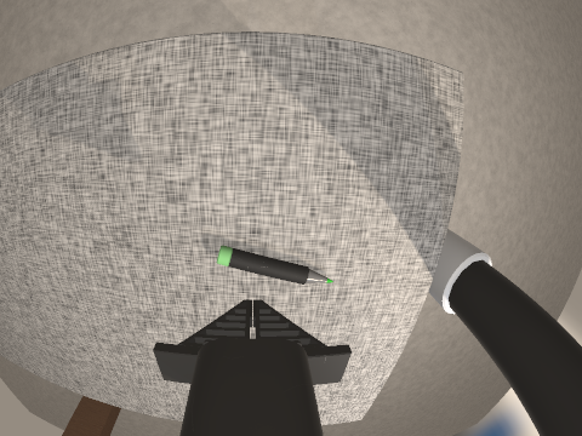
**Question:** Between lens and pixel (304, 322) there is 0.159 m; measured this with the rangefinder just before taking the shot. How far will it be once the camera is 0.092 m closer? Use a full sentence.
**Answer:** It works out to 0.067 m.

